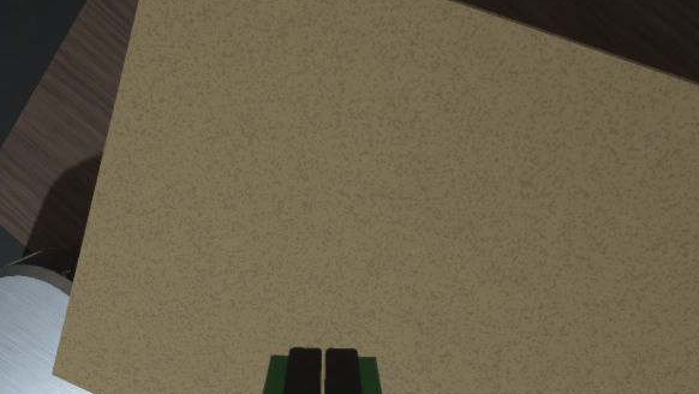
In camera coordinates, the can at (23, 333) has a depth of 0.283 metres.
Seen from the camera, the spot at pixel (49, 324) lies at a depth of 0.279 metres.
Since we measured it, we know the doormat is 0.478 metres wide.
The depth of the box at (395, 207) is 0.193 metres.
